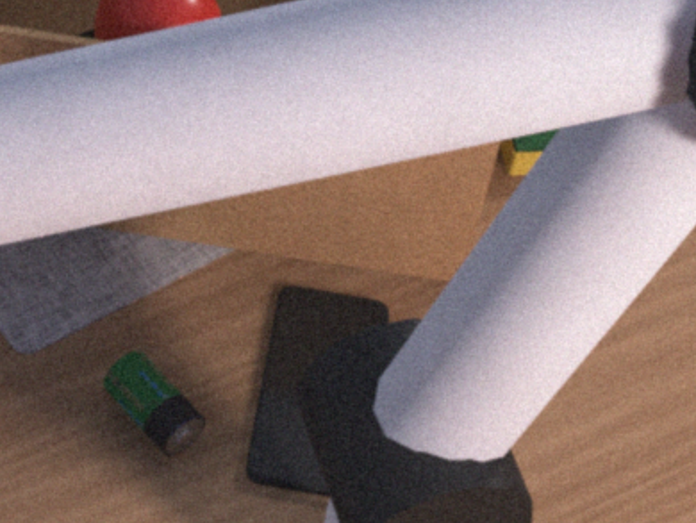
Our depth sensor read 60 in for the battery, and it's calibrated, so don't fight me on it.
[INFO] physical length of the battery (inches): 3.6
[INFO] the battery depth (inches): 60
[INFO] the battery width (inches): 1.7
